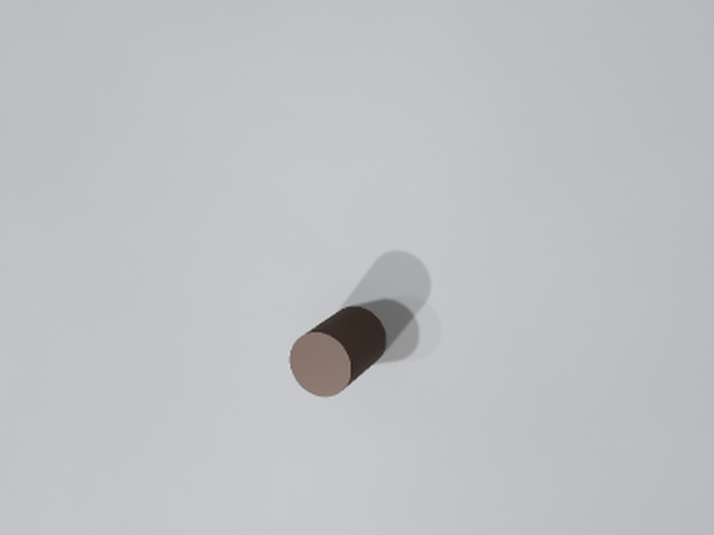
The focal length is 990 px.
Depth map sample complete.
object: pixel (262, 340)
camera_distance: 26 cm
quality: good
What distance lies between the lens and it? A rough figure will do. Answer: 26 cm
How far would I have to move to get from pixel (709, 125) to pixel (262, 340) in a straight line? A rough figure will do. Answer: 12 cm
